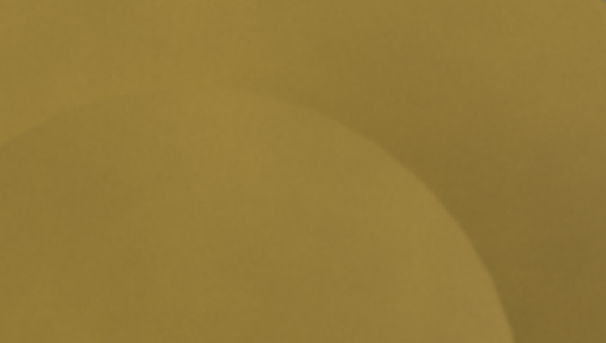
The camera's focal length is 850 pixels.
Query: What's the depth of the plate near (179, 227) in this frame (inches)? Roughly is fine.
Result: 7
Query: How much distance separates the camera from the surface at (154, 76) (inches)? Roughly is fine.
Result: 7
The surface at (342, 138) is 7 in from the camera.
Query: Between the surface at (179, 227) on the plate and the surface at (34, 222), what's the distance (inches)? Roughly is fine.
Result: 1
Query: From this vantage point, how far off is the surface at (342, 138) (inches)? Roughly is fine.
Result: 7
